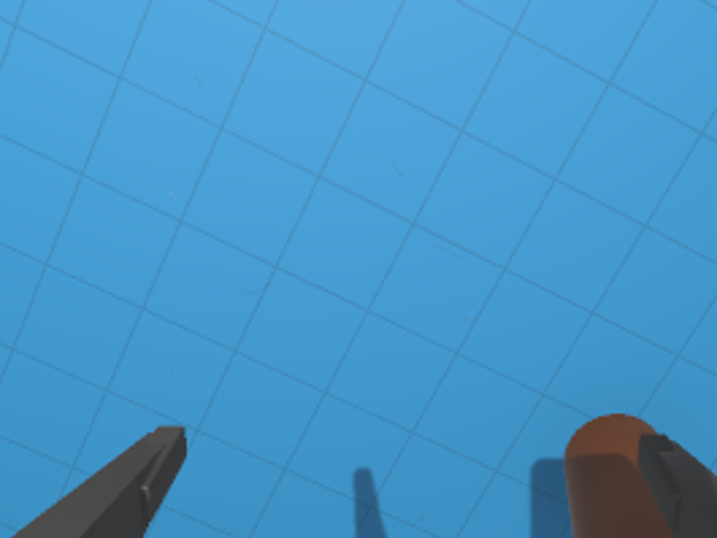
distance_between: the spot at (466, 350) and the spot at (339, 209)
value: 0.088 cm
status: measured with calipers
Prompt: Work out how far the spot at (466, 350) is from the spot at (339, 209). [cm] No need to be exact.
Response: 0.088 cm can't be right. It looks like about 9 cm.

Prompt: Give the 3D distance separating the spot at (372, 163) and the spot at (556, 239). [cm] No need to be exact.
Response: 9 cm

